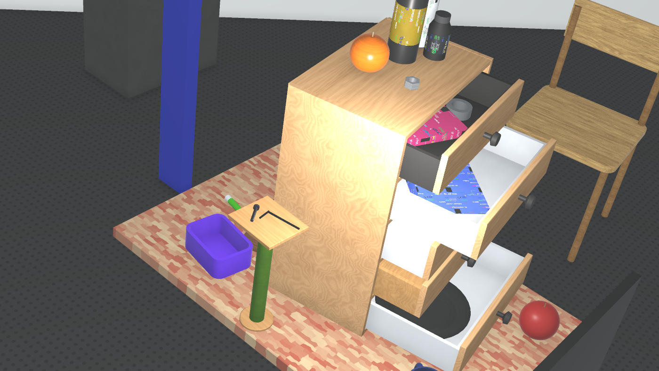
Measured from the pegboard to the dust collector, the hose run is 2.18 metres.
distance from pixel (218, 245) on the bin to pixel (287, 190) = 0.31 metres
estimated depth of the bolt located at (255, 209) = 1.67 metres
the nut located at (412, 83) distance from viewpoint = 1.65 metres
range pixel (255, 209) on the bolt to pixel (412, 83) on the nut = 0.37 metres
